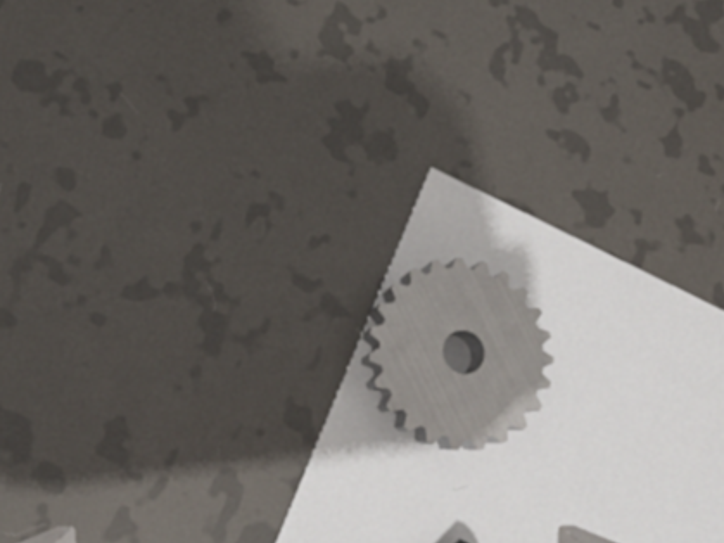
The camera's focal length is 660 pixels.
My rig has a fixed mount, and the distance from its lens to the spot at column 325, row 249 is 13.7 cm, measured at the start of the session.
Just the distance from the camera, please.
It's 13.7 cm, as stated.

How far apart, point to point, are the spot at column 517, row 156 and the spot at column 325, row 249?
5 cm

